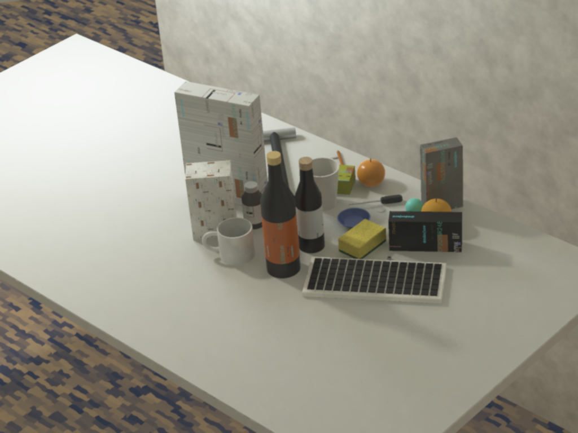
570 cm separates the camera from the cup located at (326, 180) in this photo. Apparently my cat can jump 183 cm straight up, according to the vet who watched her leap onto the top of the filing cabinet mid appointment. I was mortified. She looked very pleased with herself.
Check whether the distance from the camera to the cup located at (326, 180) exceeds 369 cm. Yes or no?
Yes.
